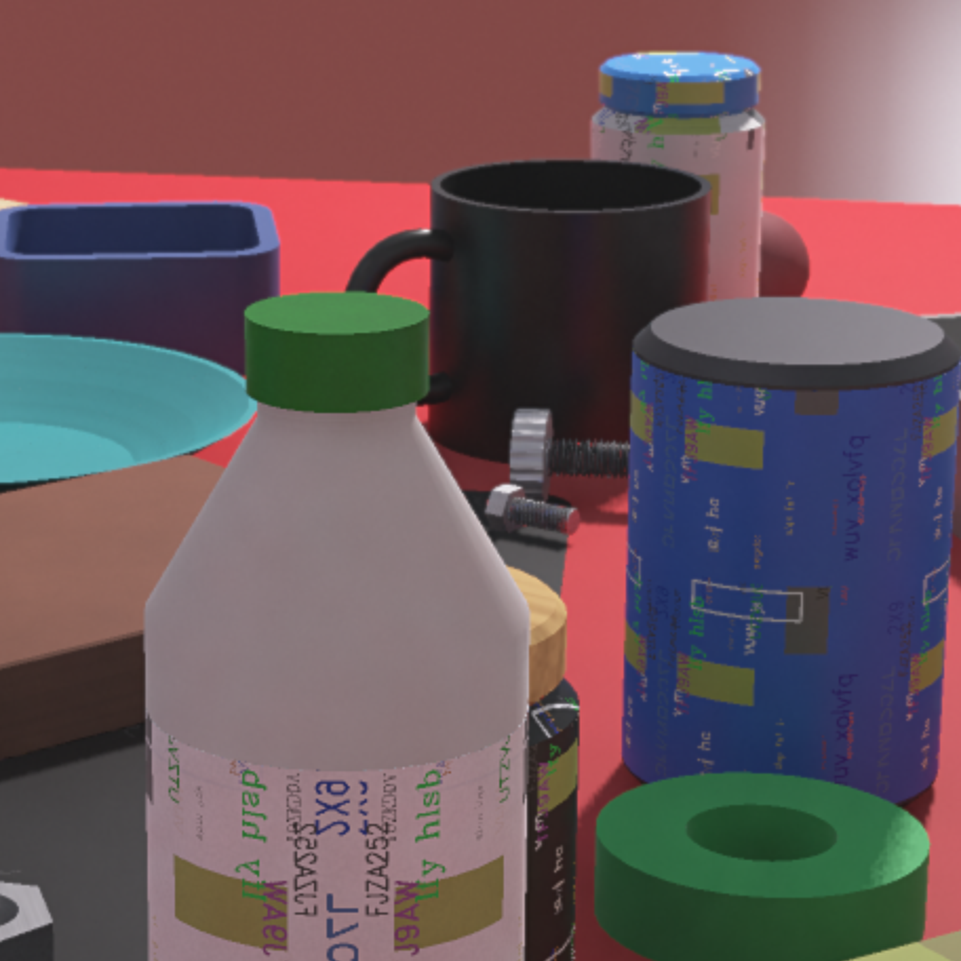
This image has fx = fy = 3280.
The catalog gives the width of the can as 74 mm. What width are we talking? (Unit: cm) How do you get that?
True size ≈ 7.4 cm (your figure)
So the width is 7.4 cm.
